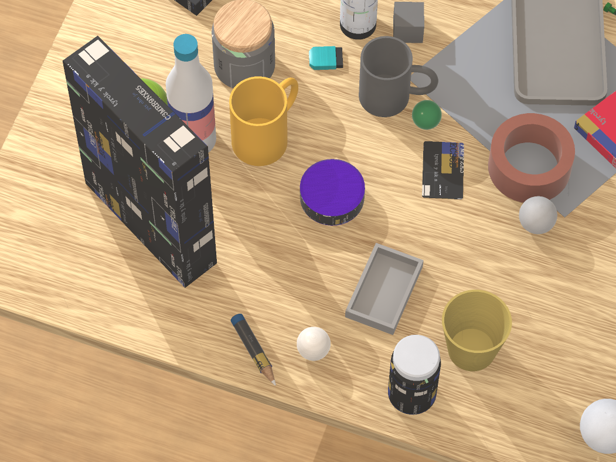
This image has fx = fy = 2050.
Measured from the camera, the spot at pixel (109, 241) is 9 feet away.
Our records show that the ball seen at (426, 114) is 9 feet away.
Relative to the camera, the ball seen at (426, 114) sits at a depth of 9 feet.
